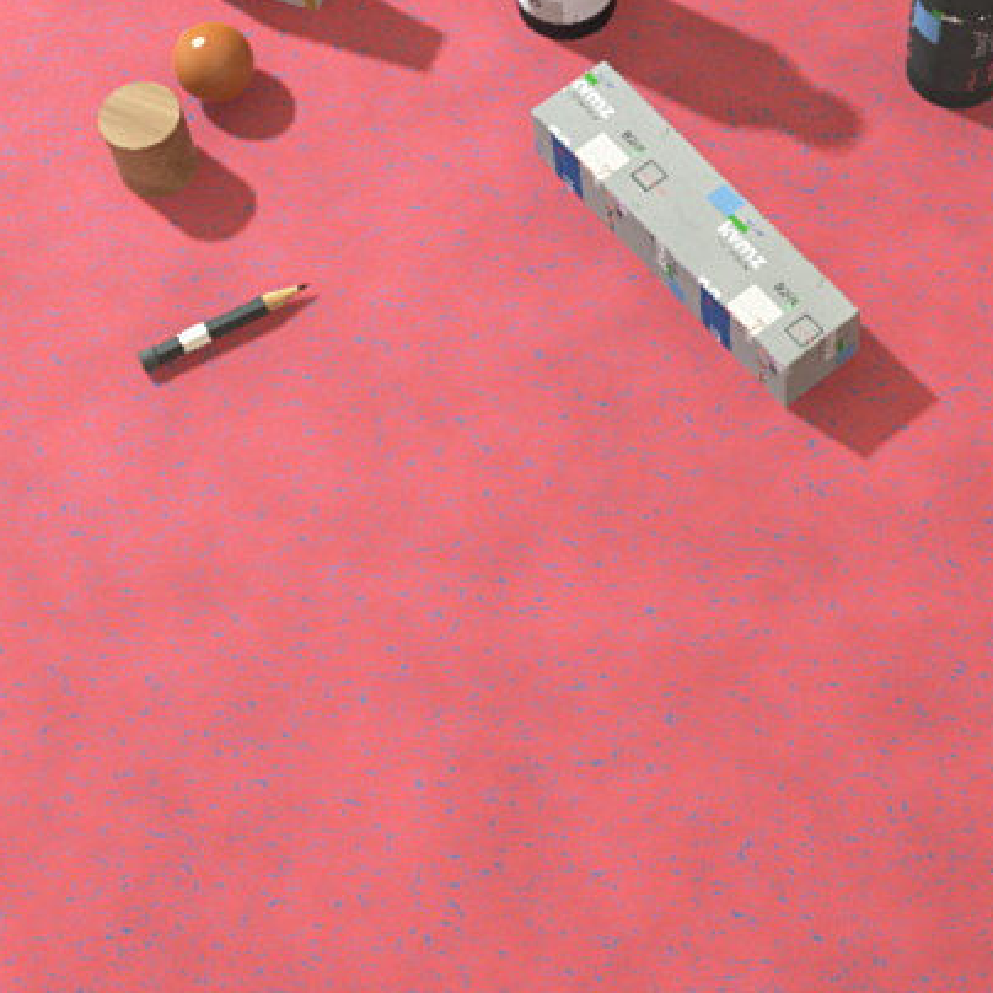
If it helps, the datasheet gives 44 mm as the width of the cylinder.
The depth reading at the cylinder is 1283 mm.
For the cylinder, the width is 44 mm.
